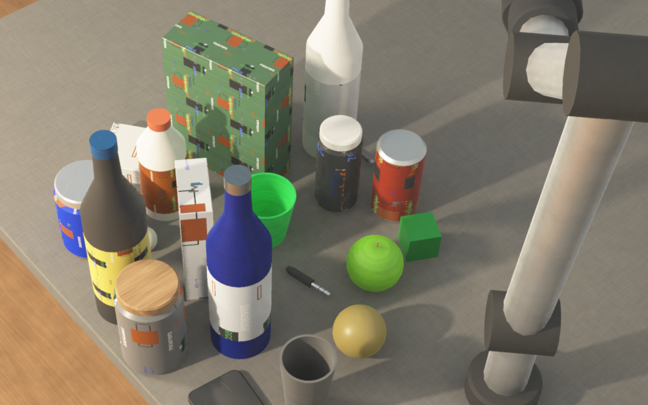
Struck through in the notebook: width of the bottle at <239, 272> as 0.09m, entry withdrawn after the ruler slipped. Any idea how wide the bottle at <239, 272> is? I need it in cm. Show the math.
Distance ≈ 134.1 cm
Edge pixels: (206, 261), (271, 261)
Size in pixels = 271 - 206 = 65 px
Focal length ≈ 1170 px
Actual size = distance * size in pixels / focal length = 134.1 * 65 / 1170 = 7.5 cm
